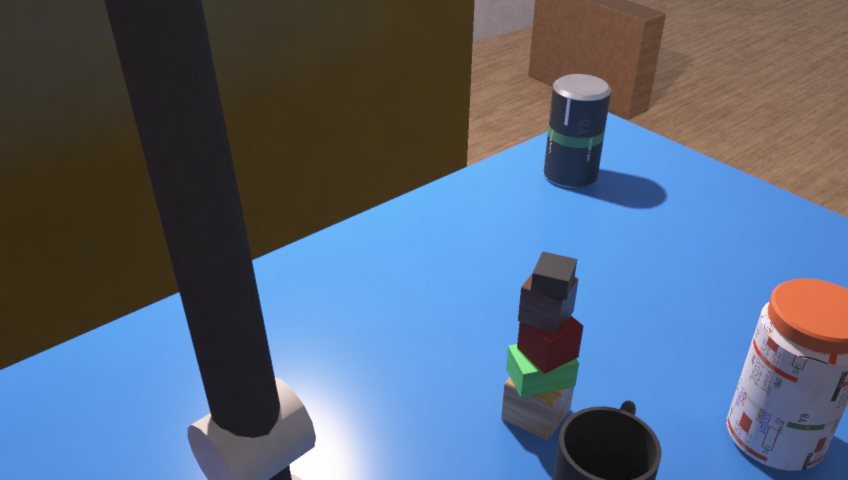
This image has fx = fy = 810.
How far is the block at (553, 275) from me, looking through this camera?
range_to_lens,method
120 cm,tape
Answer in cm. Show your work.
Depth ≈ 120.0 cm, as given
Answer: 120.0 cm
